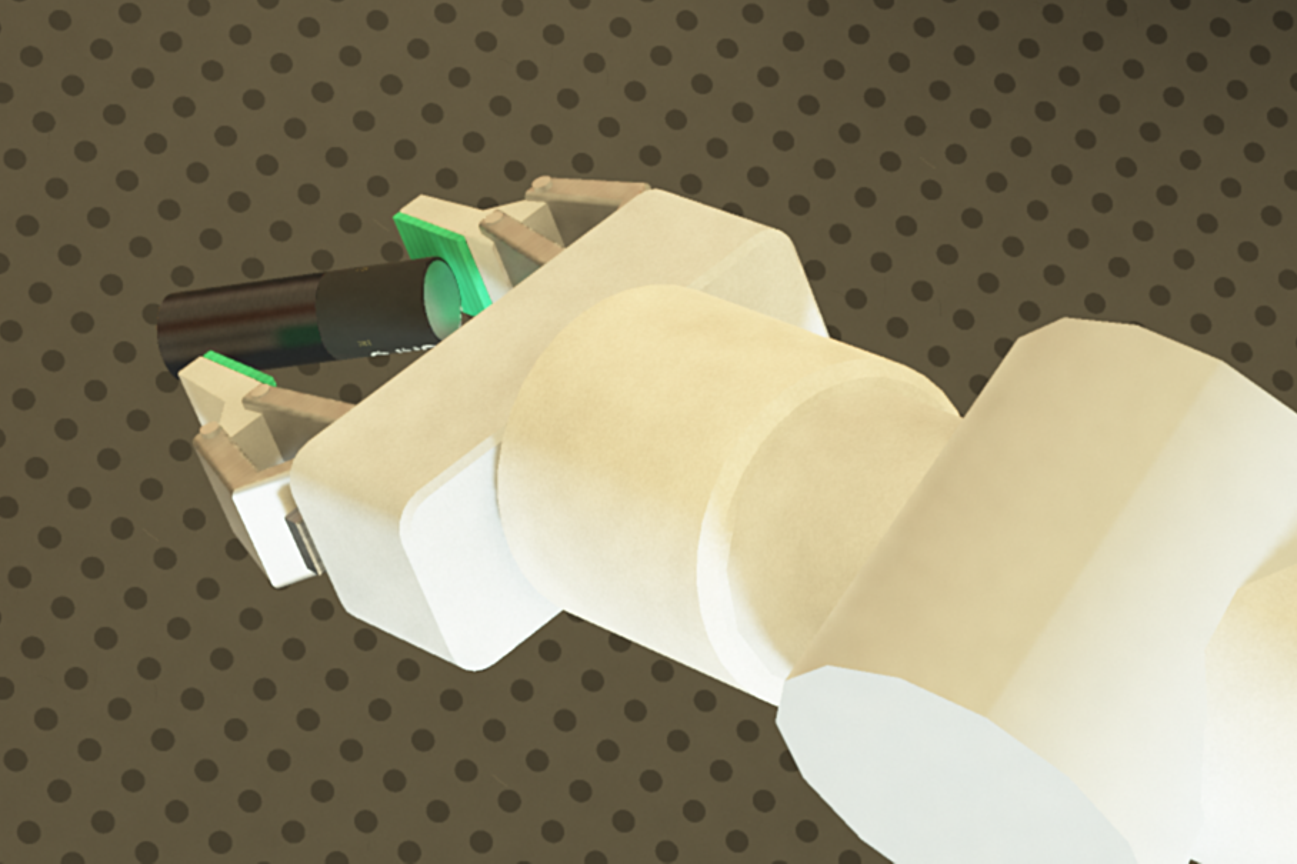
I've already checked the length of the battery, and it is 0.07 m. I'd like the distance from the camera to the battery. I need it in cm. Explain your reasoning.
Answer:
Physical size = 7.0 cm (your figure)
Opposite edges: (157, 340), (460, 298)
Apparent size = √((460 - 157)² + (340 - 298)²) = 306 px
Focal length ≈ 5530 px
Depth = focal length × physical size / apparent size = 5530 × 7.0 / 306 = 126.5 cm
